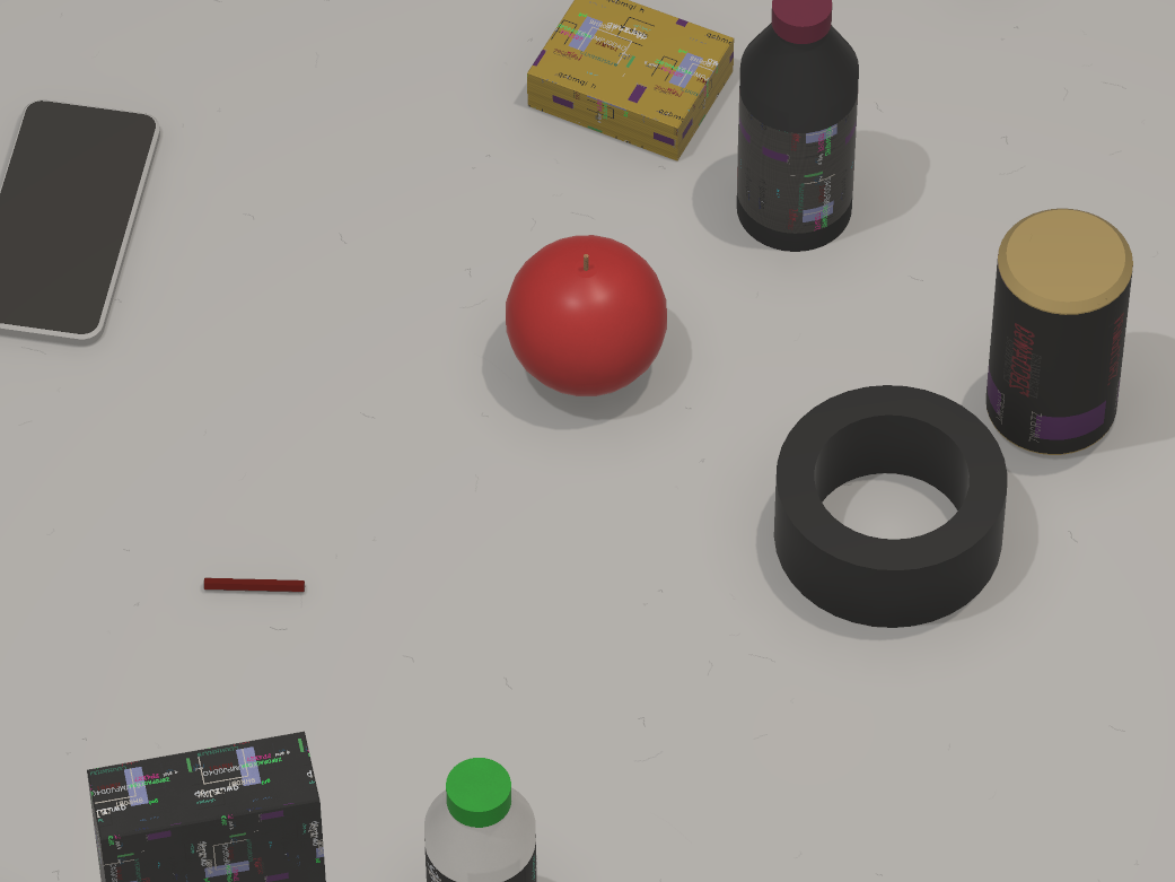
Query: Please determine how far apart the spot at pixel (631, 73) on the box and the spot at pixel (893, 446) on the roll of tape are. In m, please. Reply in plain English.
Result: Taking depth into account, the spot at pixel (631, 73) on the box and the spot at pixel (893, 446) on the roll of tape are 0.27 m apart.
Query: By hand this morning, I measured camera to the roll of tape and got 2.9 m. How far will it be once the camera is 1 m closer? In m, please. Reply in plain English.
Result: That would be 1.9 m.
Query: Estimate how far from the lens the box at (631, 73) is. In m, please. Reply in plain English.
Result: The range from the camera to the box at (631, 73) is 3.04 m.
